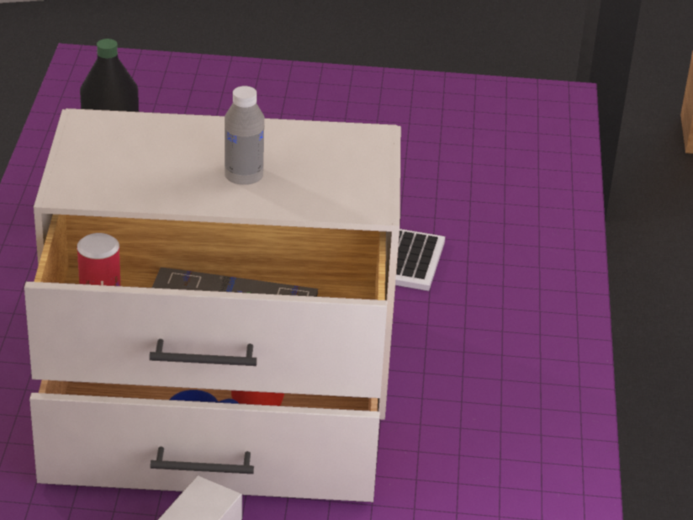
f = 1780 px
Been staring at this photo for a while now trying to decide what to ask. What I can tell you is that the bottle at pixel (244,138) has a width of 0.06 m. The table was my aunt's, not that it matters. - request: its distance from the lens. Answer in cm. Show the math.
True size = 6.0 cm, as given
Opposite edges: (224, 135), (263, 135)
Size in the image = 263 - 224 = 39 px
Distance = focal length * true size / size in the image = 1780 * 6.0 / 39 = 273.8 cm
